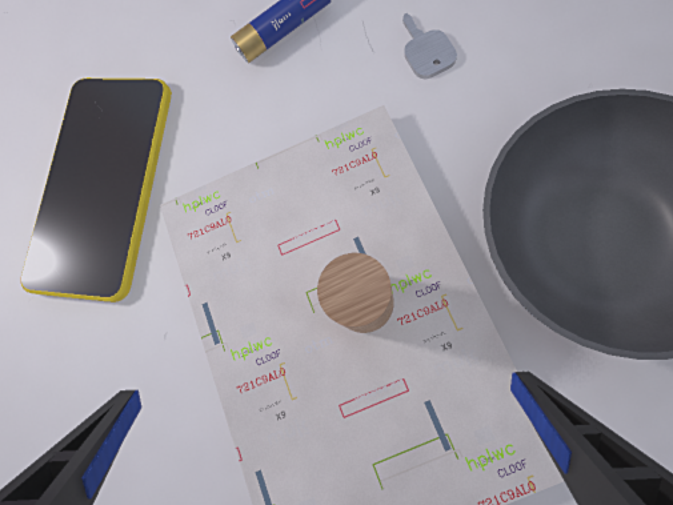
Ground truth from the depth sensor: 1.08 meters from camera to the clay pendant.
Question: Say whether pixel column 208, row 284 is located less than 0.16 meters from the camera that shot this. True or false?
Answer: false

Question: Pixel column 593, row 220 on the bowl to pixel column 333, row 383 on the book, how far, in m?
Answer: 0.16

